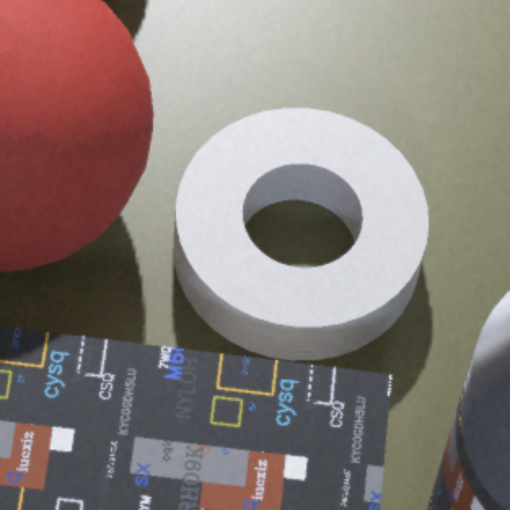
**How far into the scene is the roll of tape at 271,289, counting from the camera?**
680 mm

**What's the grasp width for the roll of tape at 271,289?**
66 mm

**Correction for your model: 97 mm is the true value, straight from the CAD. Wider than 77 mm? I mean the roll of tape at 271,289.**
yes

